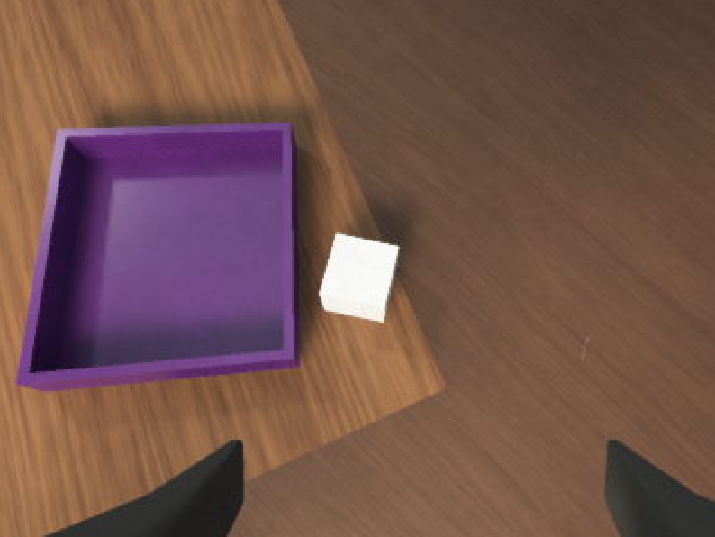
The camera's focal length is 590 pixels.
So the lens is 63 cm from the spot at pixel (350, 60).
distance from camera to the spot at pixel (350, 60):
63 cm
